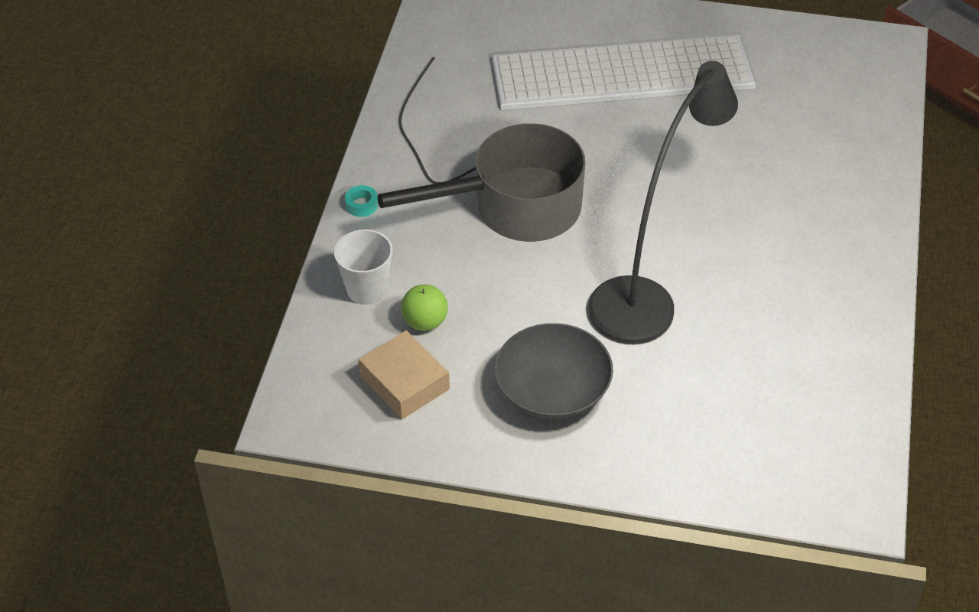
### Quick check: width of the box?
Around 11 cm

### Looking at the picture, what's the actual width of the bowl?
Around 17 cm

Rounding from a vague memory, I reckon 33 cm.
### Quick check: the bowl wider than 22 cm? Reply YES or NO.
NO

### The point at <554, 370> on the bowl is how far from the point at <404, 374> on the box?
Around 22 cm

